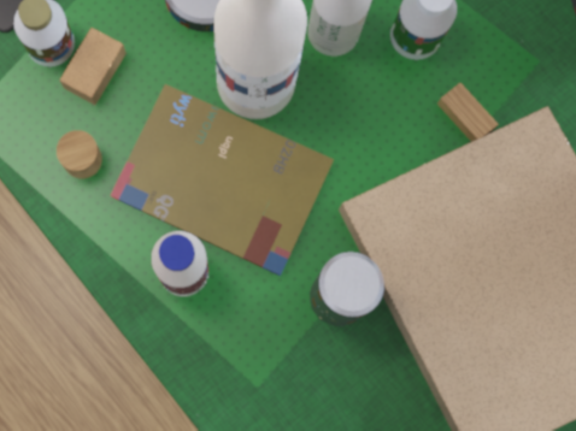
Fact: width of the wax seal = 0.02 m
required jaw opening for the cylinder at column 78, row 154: 0.04 m.
